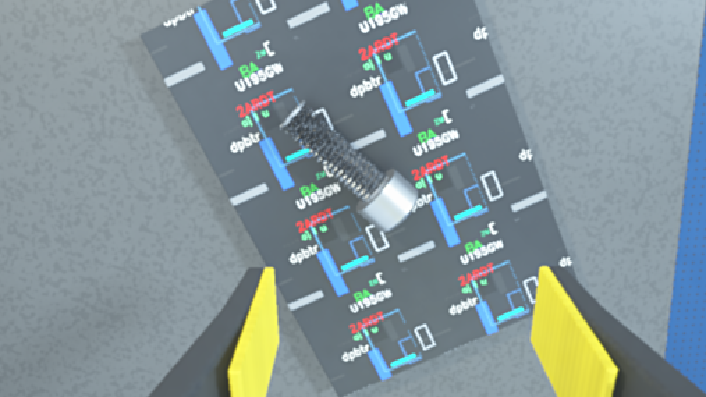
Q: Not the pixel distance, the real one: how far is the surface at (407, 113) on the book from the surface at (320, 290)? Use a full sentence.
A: A string stretched from the surface at (407, 113) on the book to the surface at (320, 290) would measure 95 mm.
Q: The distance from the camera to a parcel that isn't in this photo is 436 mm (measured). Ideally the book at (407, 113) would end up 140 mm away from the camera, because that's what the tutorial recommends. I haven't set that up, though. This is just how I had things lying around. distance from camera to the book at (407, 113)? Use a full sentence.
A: The book at (407, 113) is at a depth of 237 mm.
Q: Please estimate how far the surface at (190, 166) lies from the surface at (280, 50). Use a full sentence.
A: The direct distance between the surface at (190, 166) and the surface at (280, 50) works out to 72 mm.
